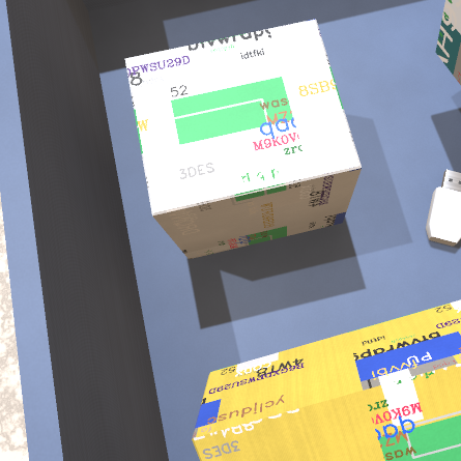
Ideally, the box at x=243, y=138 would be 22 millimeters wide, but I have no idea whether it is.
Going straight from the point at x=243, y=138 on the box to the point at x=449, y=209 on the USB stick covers 122 millimeters.
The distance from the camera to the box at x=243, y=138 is 211 millimeters.
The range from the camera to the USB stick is 275 millimeters.
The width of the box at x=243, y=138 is 82 millimeters.
